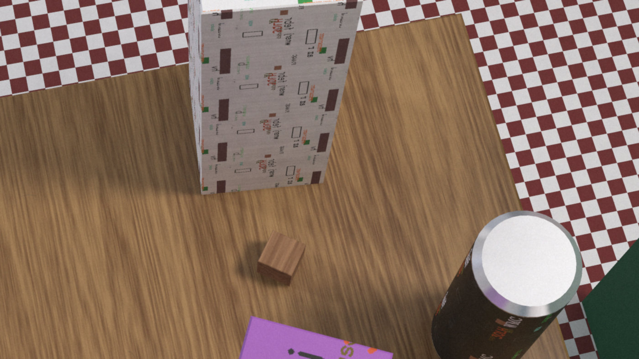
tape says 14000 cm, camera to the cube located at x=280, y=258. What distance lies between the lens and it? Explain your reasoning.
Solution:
14000 cm can't be right, so I'll go by the picture.
Real size: about 2.1 cm
Endpoints: (263, 250), (298, 266)
Apparent size = sqrt((298 - 263)^2 + (266 - 250)^2) = 38 px
Focal length: about 1390 px
Distance = focal length * real size / apparent size = 1390 * 2.1 / 38 = 76.8 cm
